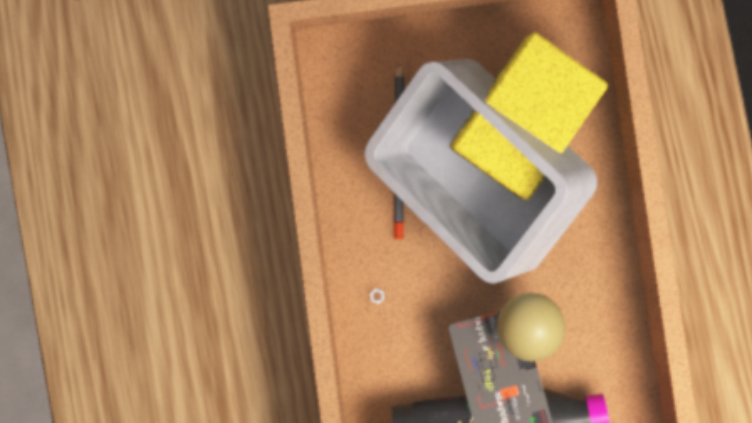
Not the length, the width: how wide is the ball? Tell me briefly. The width of the ball is 0.046 meters.
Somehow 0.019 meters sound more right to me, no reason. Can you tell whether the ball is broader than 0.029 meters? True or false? true
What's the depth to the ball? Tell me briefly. Measured from the camera, the ball is 1.174 meters away.
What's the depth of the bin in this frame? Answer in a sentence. Relative to the camera, the bin sits at a depth of 1.247 meters.
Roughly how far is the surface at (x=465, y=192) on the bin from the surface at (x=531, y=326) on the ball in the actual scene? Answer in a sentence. The surface at (x=465, y=192) on the bin and the surface at (x=531, y=326) on the ball are 0.12 meters apart.
